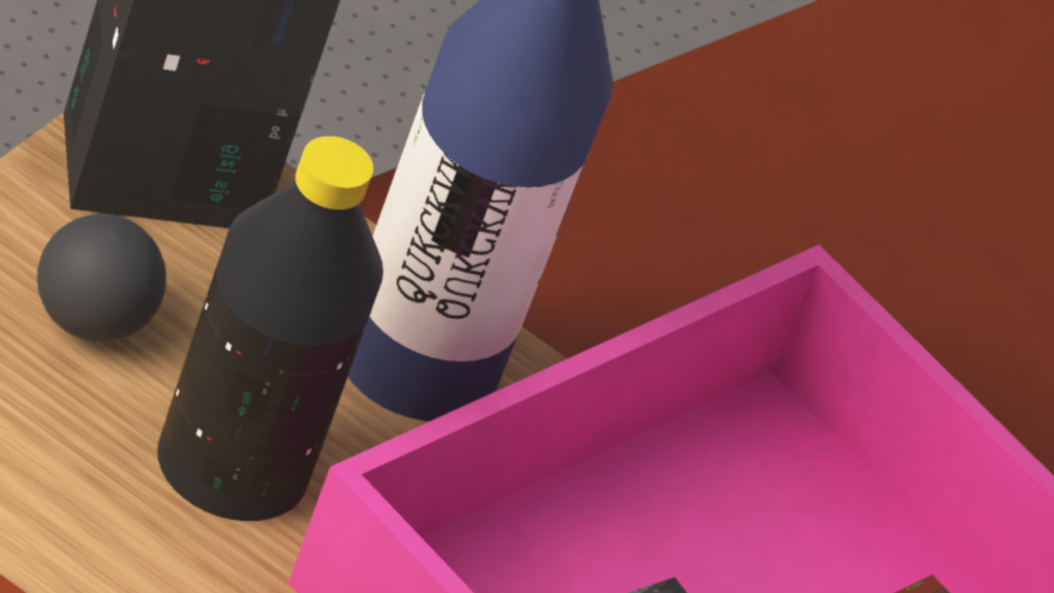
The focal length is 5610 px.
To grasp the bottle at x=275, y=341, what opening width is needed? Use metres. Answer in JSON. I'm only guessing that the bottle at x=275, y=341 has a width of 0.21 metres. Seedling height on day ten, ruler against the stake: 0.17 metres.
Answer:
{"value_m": 0.07}
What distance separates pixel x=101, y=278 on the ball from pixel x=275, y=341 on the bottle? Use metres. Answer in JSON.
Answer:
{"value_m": 0.12}
